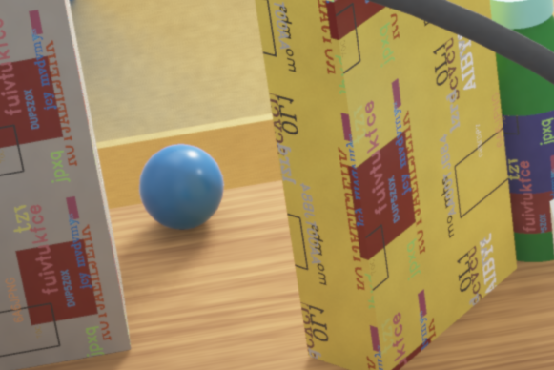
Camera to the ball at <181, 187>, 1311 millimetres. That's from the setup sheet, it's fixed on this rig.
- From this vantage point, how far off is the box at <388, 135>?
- Around 1152 millimetres
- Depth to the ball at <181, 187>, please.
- 1311 millimetres
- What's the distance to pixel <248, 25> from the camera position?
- Around 2819 millimetres
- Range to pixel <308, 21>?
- Around 1113 millimetres
